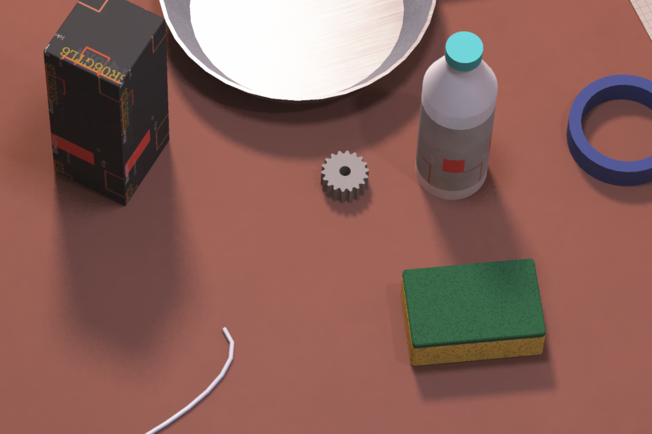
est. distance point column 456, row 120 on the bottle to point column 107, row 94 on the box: 0.3 m
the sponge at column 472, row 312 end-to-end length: 0.1 m
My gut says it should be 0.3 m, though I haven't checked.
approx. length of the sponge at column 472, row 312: 0.1 m
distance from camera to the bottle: 2.7 m
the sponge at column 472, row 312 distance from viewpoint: 2.8 m
